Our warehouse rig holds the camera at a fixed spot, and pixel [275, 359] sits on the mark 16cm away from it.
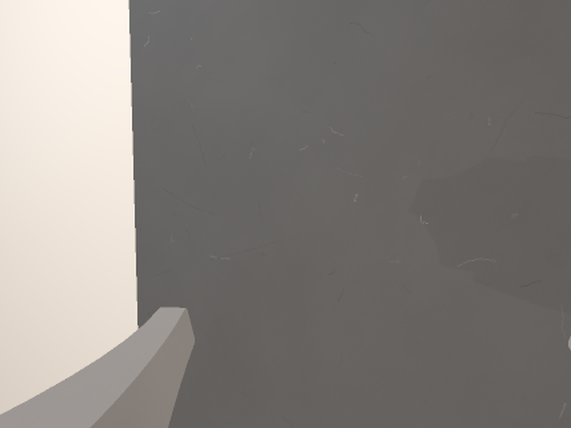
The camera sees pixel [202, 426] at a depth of 17.2cm.
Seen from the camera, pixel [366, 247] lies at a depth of 14.8cm.
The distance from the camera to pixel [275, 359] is 16cm.
